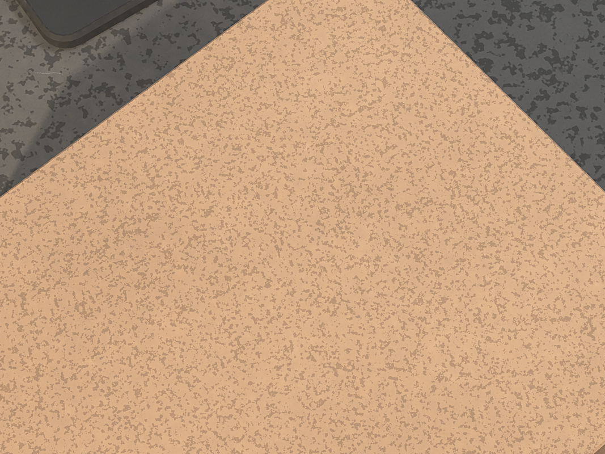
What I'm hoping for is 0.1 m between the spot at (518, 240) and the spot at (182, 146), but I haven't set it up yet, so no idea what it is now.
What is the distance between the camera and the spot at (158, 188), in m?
0.506 metres
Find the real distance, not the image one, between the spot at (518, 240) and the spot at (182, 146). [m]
0.107 metres
